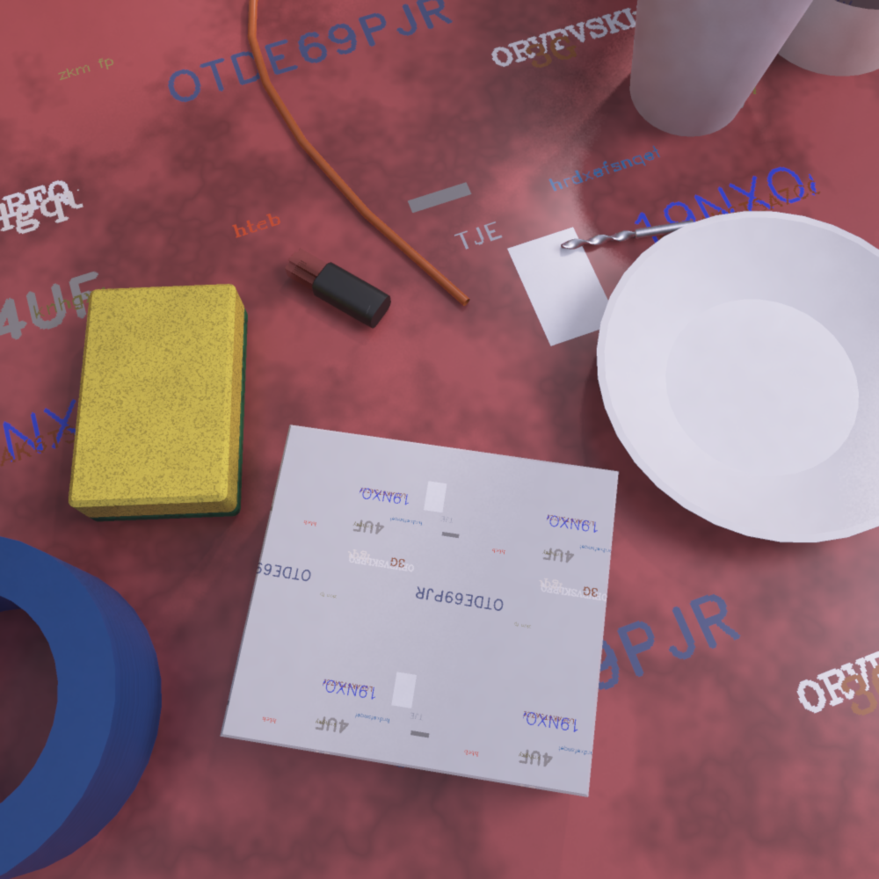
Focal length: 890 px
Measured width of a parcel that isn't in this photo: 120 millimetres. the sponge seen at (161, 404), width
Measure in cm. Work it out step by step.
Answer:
Depth: about 34.9 cm
Endpoints: (79, 399), (243, 405)
Apparent size = sqrt((243 - 79)^2 + (405 - 399)^2) = 164 px
Actual size = depth * apparent size / focal length = 34.9 * 164 / 890 = 6.4 cm
